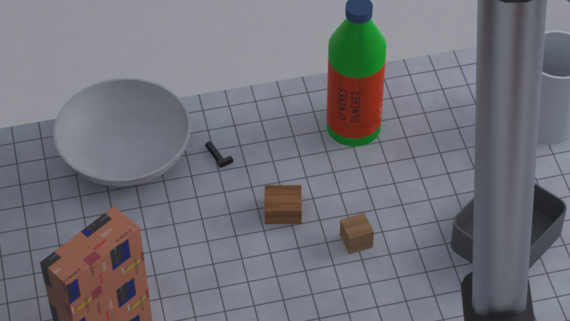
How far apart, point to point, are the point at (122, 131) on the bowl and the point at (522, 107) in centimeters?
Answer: 71.6
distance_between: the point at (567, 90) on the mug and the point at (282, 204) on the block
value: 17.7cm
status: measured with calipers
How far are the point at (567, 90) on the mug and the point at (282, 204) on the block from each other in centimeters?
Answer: 17.7
